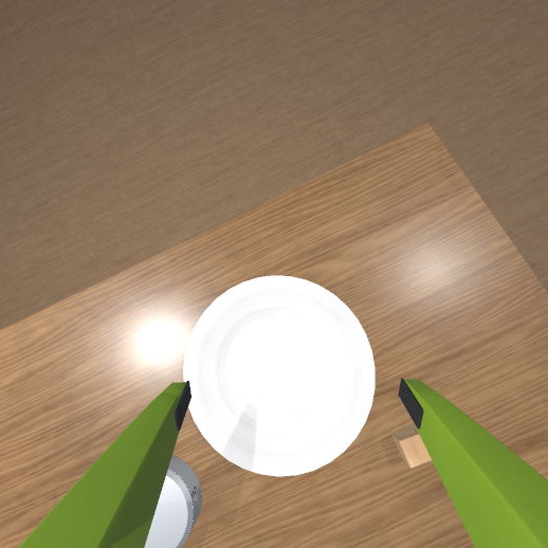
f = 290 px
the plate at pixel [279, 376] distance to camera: 33 cm.
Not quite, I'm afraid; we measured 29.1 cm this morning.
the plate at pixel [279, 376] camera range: 29.1 cm.
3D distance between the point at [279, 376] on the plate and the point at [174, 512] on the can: 14.6 cm.
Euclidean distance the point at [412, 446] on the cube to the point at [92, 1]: 221.5 cm.
